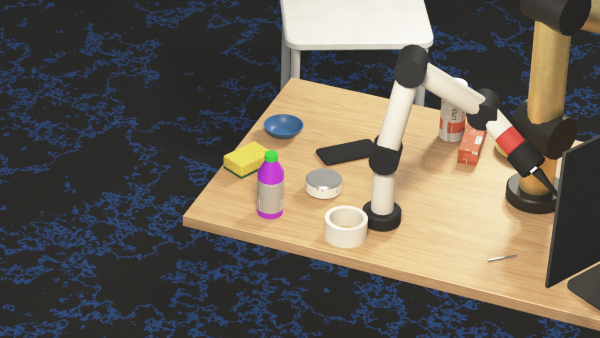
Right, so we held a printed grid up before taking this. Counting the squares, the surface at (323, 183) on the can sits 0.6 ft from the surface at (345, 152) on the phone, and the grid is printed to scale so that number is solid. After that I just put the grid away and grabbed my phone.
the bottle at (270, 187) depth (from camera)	12.3 ft
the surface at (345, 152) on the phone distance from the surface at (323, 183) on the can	0.6 ft
